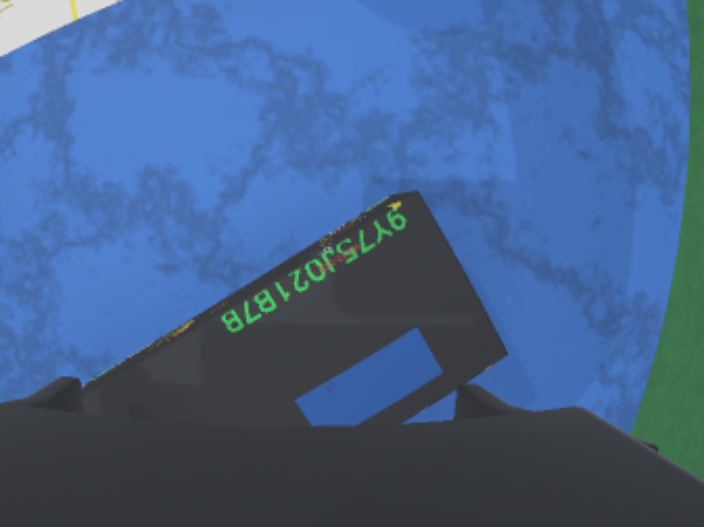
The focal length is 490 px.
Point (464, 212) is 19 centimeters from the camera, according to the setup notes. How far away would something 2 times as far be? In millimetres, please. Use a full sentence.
It works out to 380mm.
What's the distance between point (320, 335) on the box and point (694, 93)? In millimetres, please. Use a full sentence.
The Euclidean distance from point (320, 335) on the box to point (694, 93) measures 1380mm.
